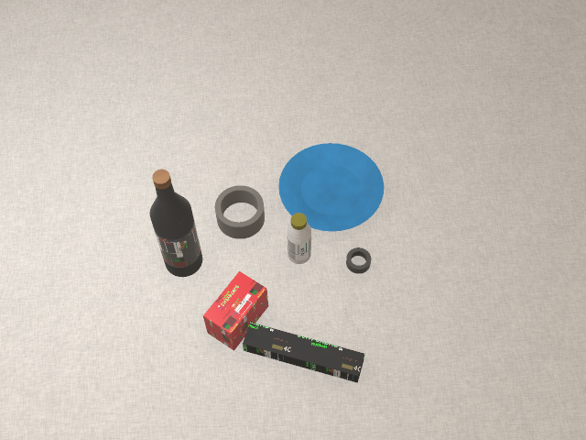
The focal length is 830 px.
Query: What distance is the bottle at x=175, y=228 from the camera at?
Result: 1.48 m
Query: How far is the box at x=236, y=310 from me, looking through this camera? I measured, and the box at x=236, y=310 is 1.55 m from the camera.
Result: 1.55 m
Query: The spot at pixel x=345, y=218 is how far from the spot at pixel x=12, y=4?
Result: 1.04 m
